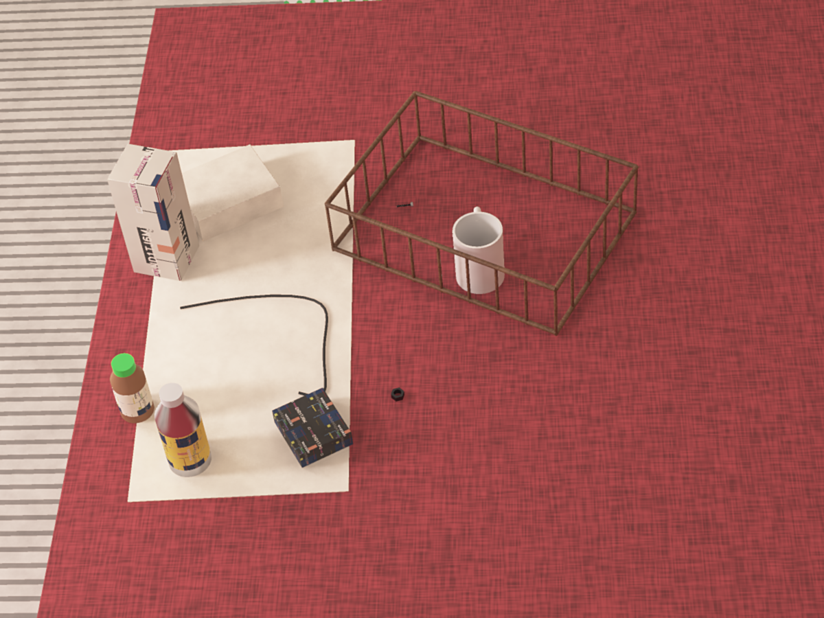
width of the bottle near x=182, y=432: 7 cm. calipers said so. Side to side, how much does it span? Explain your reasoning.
Real size ≈ 7.0 cm (as stated)
So the width is 7.0 cm.
